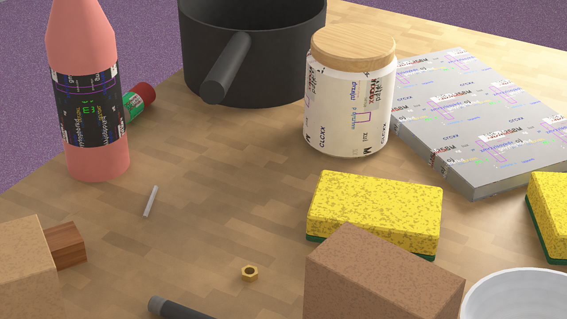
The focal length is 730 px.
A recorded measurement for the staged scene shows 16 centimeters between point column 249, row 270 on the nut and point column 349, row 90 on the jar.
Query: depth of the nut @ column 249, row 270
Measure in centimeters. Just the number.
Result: 47
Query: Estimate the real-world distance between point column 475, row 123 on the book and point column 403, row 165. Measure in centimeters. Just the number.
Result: 8
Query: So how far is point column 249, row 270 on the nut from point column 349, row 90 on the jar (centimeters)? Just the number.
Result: 16
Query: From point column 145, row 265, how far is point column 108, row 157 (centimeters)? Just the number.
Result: 10
